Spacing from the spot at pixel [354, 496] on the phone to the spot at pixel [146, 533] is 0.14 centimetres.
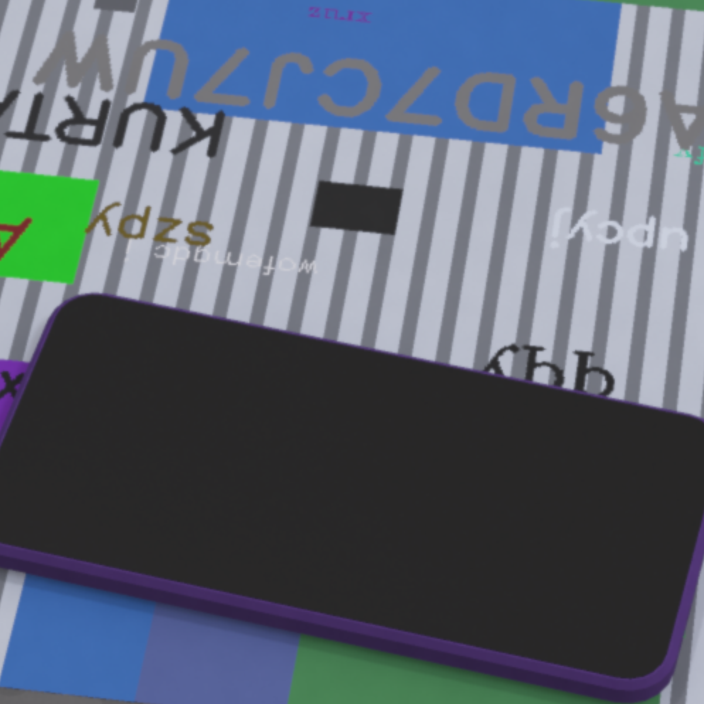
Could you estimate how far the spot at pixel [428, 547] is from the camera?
The spot at pixel [428, 547] sits about 74.8 centimetres away.

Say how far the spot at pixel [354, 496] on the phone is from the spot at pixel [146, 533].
0.14 centimetres can't be right. It looks like about 4.7 centimetres.

